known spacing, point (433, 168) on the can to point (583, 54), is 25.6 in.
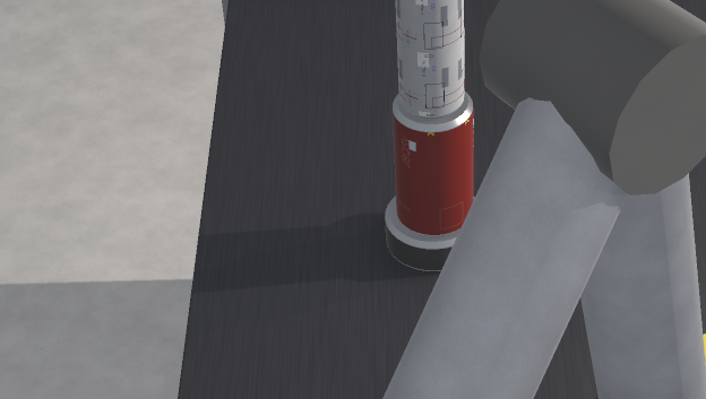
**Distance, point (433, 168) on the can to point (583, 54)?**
25.6 in

